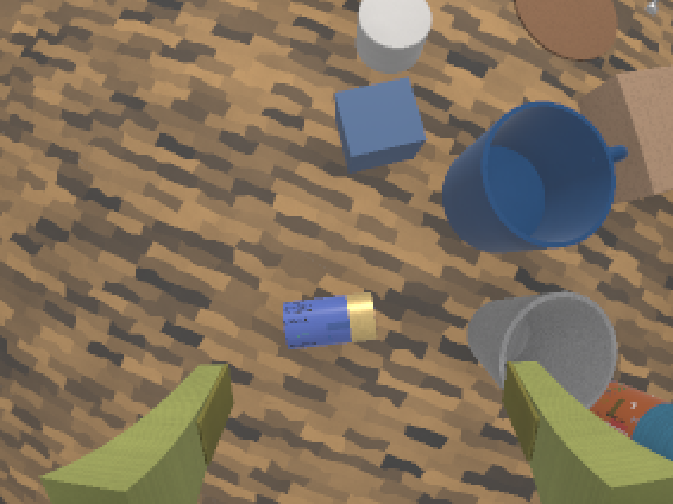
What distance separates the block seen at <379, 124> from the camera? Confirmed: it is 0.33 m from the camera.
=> 0.33 m
